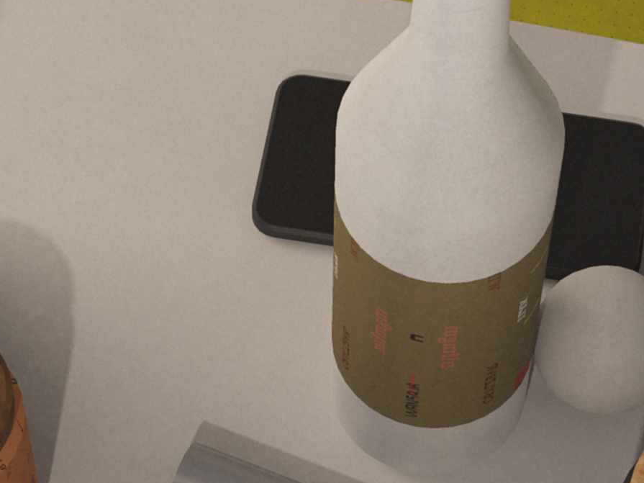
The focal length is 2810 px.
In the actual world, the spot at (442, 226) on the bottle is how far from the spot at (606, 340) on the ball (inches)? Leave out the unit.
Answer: 6
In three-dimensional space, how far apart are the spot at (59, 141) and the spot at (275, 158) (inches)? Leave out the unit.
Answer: 3.5
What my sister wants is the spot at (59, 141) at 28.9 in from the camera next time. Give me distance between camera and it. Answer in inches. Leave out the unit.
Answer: 45.2
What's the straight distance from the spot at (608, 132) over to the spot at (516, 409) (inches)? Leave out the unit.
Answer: 5.5
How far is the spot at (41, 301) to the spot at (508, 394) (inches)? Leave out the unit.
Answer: 7.7
